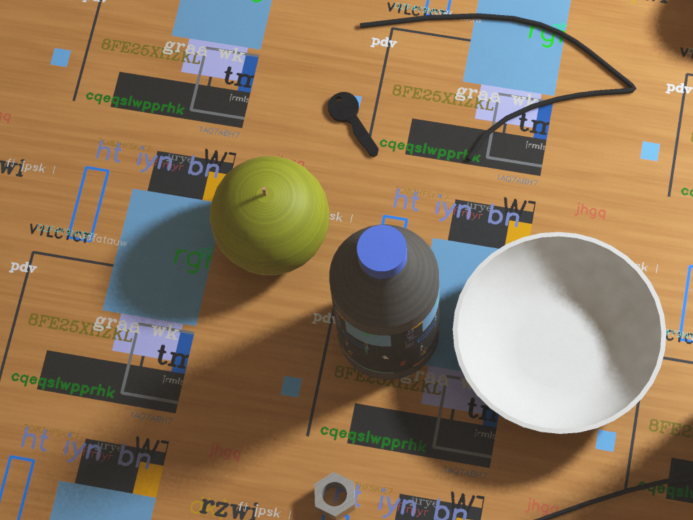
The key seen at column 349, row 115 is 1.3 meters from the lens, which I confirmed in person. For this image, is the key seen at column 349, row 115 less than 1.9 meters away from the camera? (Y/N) Y
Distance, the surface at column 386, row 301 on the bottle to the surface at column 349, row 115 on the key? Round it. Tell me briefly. I get 0.2 meters.
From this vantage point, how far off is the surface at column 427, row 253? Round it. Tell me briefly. It's 1.2 meters away.
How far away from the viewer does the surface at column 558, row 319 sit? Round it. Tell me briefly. It's 1.2 meters away.
